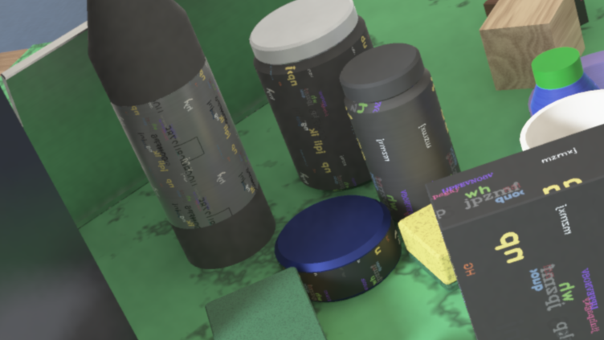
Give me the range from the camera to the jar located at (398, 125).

Around 0.76 m.

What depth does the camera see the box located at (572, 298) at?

I'd say 0.526 m.

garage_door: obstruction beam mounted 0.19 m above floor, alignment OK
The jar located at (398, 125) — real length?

Looks like 0.116 m.

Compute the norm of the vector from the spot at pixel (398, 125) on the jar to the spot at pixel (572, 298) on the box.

Approximately 0.259 m.

